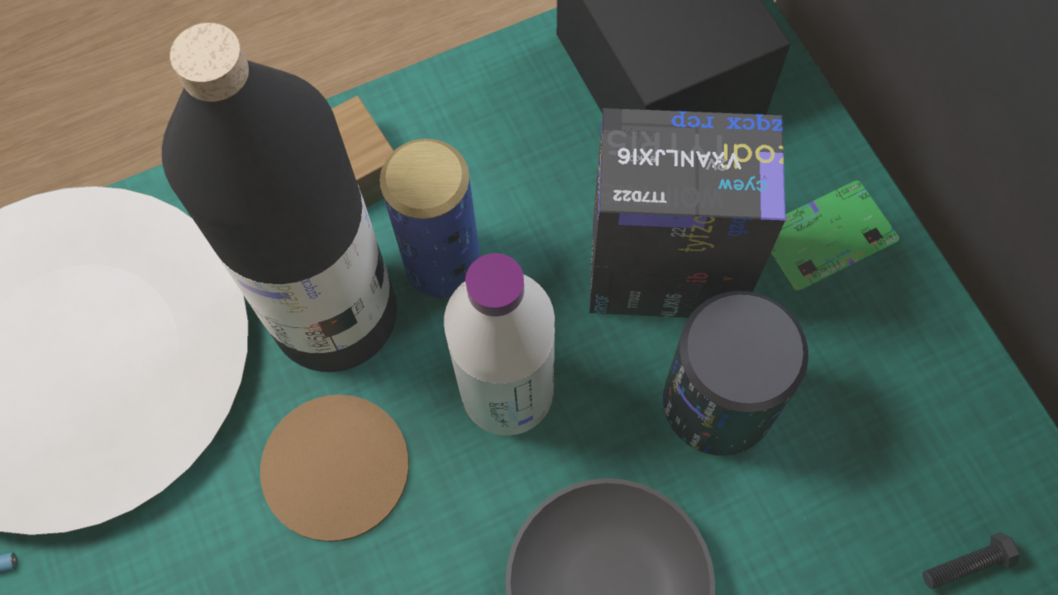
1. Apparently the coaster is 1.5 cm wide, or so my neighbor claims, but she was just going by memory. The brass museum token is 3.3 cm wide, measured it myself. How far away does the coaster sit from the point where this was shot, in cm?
72.5
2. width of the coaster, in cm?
9.5
